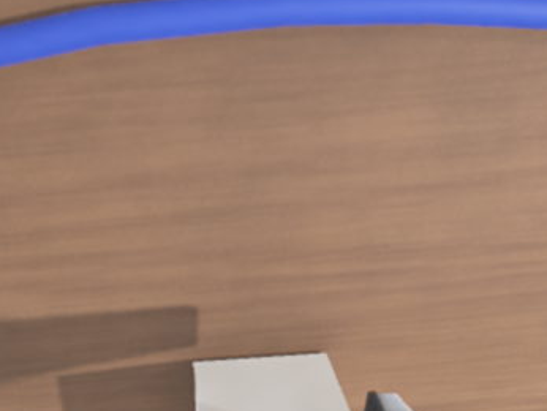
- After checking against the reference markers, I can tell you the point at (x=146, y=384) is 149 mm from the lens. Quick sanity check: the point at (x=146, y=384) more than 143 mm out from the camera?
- yes
